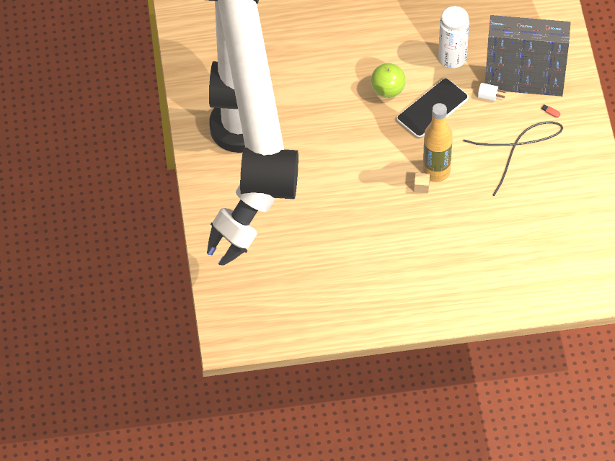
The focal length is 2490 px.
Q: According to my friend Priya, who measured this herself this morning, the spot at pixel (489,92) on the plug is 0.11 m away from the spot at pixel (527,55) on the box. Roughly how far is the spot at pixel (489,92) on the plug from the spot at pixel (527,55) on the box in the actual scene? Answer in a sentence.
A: It comes to 0.11 m.
